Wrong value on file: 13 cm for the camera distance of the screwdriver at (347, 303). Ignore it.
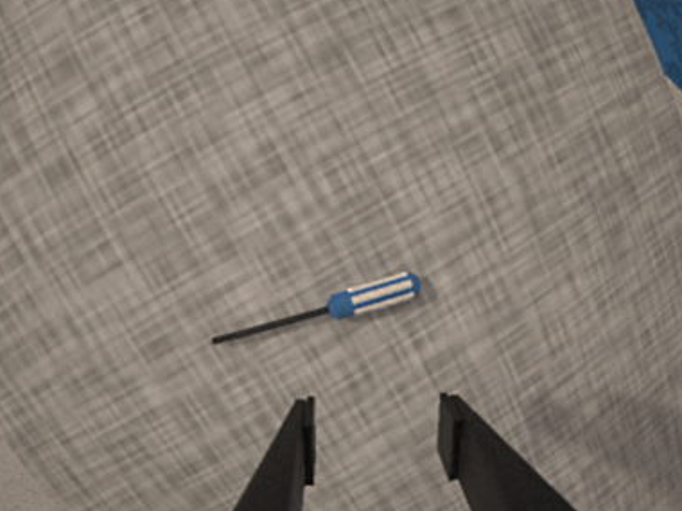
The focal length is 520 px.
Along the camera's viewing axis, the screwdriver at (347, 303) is 22 cm out.
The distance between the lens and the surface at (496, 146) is 23.7 cm.
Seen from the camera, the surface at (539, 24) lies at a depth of 23.3 cm.
